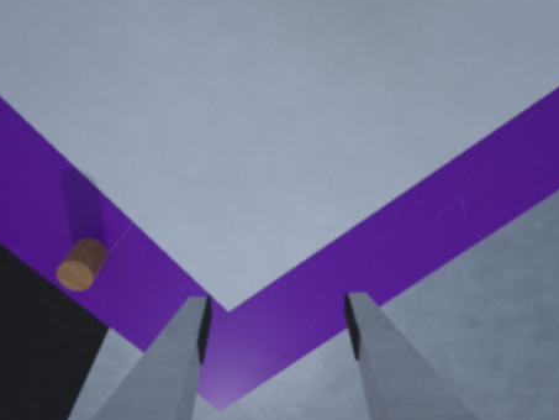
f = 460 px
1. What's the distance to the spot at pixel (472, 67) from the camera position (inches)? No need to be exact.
9 inches
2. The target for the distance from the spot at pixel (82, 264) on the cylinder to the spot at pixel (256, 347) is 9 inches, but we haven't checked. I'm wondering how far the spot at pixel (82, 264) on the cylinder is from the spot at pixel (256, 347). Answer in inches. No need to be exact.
5 inches
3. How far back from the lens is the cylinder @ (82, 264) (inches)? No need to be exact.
9 inches
